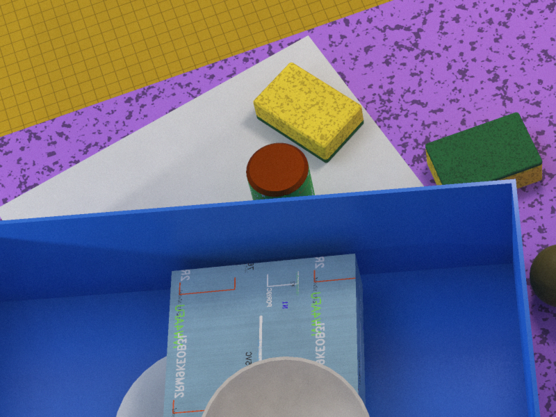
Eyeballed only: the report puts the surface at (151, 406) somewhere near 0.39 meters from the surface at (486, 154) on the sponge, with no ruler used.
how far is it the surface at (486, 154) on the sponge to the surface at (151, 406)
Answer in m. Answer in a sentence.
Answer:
The direct distance between the surface at (486, 154) on the sponge and the surface at (151, 406) works out to 0.45 meters.
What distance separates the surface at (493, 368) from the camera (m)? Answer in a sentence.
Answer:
The depth of the surface at (493, 368) is 1.77 meters.
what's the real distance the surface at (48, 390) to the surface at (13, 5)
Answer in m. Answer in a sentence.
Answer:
The vector from the surface at (48, 390) to the surface at (13, 5) has a length of 1.26 meters.
